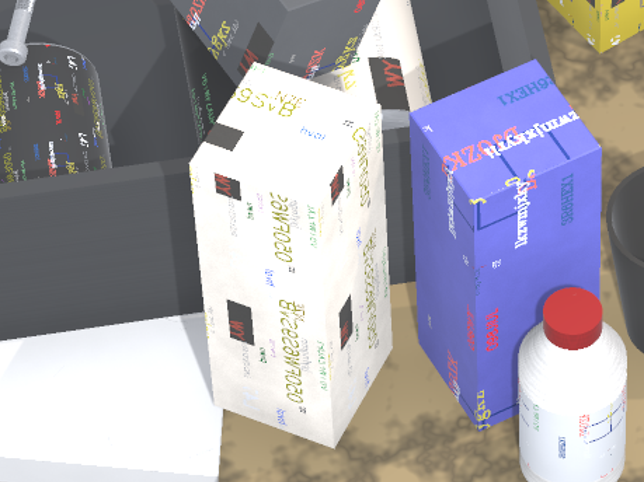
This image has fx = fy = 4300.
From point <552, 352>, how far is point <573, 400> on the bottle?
0.1 feet
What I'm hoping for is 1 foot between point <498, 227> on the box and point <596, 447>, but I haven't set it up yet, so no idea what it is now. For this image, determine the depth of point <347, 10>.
7.5 feet
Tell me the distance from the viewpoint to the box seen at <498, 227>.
7 feet
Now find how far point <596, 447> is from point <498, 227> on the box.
0.5 feet
